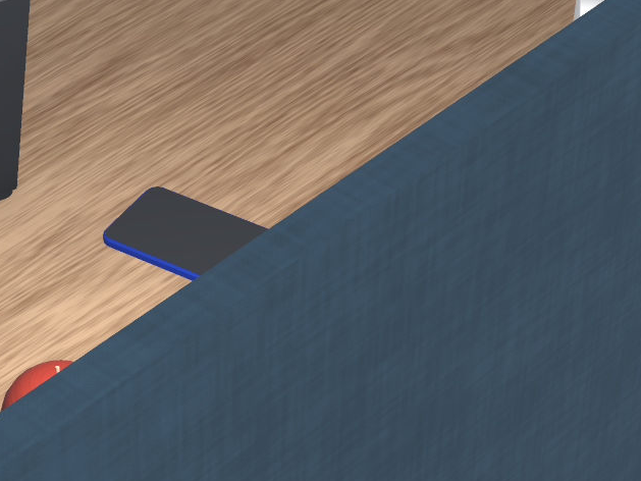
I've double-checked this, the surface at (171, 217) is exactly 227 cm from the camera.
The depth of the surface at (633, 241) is 139 cm.
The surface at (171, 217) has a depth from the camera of 227 cm.
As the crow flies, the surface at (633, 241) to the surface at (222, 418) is 35 cm.
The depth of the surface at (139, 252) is 223 cm.
